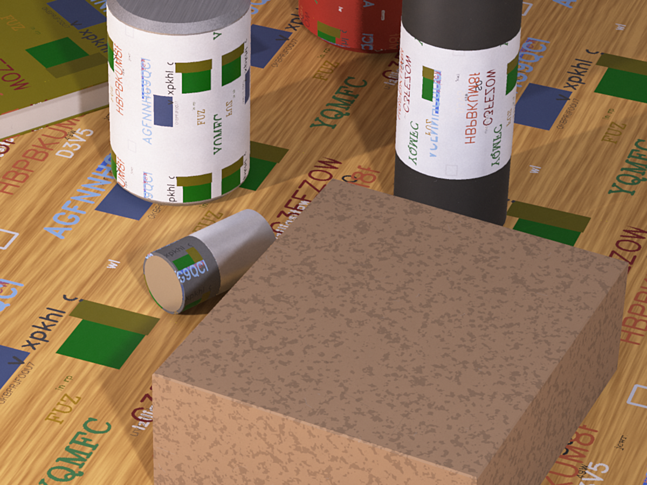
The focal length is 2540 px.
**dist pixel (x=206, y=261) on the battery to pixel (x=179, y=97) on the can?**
Estimated: 3.8 inches.

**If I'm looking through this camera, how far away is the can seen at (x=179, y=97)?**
Approximately 51 inches.

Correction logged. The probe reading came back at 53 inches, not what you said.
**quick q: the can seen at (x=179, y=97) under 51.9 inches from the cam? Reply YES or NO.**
NO

